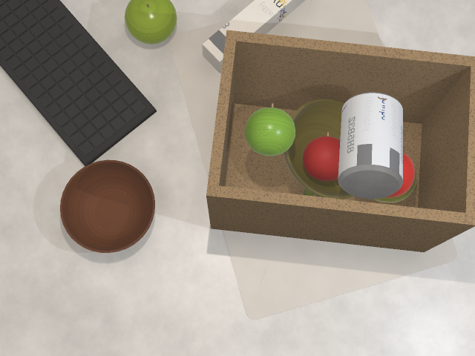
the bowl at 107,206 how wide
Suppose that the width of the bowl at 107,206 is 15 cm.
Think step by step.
Physical size = 15.0 cm (given)
So the width is 15.0 cm.
